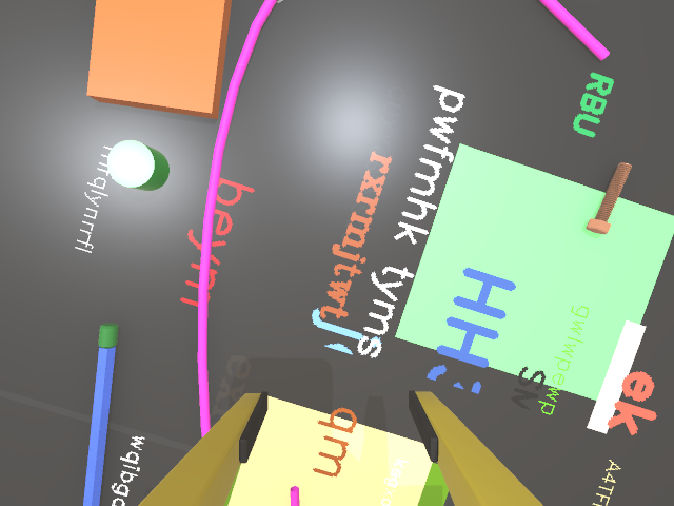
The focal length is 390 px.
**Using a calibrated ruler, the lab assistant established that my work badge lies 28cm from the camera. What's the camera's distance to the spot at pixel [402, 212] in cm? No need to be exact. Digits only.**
20

